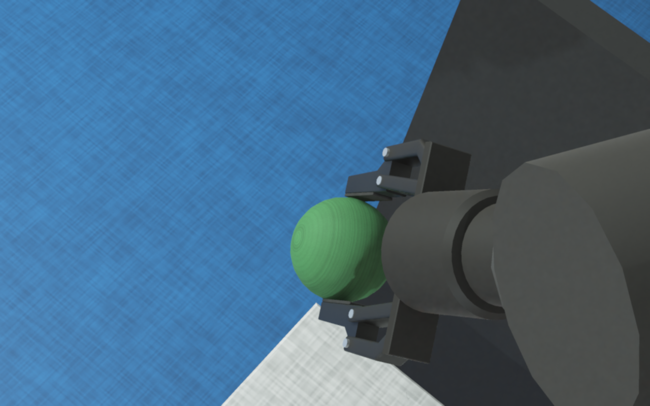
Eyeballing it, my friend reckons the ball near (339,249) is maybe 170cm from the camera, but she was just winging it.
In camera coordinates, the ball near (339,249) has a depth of 69.7cm.
